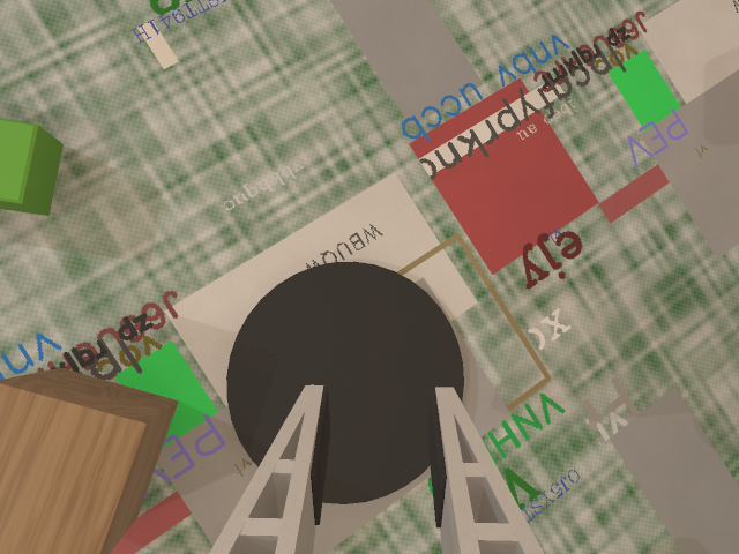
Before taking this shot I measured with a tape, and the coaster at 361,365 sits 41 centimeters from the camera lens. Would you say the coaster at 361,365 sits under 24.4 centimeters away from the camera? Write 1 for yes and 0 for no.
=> 0
